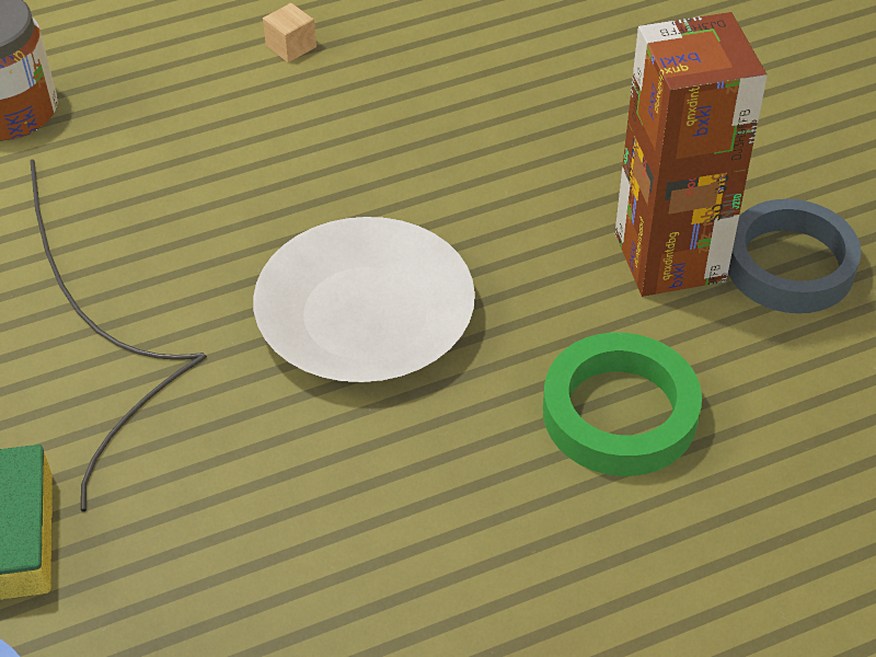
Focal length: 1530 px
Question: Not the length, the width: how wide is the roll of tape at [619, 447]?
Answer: Approx. 110 millimetres.

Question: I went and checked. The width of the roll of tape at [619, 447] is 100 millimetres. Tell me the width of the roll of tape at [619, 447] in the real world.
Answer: 100 millimetres.

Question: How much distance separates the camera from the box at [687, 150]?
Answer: Approx. 958 millimetres.

